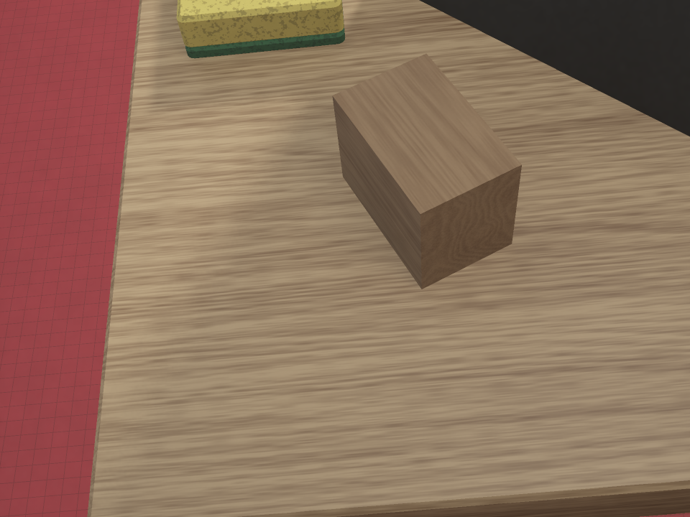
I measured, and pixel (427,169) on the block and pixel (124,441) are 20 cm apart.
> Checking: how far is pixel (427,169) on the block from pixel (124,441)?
20 cm
